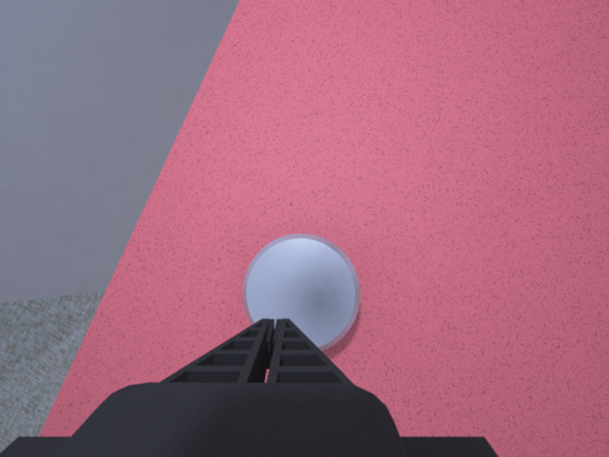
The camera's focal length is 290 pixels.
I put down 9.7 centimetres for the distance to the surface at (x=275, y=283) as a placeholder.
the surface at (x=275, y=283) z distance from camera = 20.4 centimetres
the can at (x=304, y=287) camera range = 20.1 centimetres
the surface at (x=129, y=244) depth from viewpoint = 25.4 centimetres
